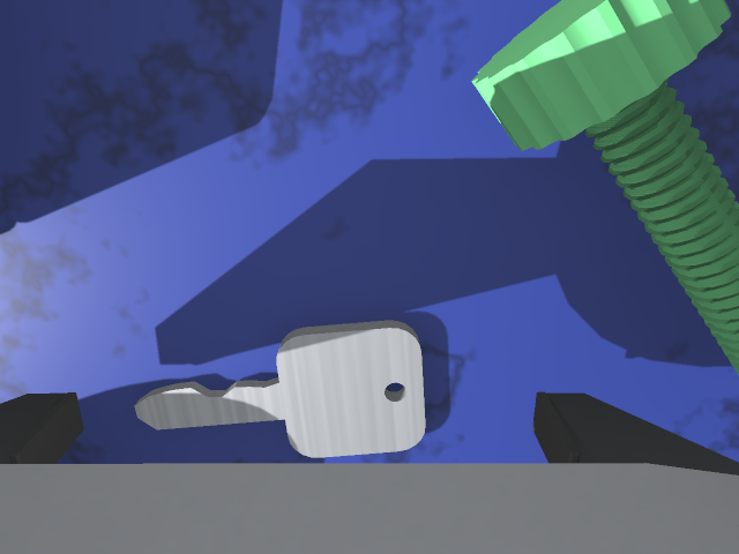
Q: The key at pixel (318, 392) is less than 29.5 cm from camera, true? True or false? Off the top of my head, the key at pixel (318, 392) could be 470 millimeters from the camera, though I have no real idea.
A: True
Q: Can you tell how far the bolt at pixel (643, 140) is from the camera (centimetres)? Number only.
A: 7
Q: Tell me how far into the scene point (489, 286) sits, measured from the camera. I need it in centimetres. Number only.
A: 9.7
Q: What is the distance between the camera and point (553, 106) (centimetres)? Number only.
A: 6.3
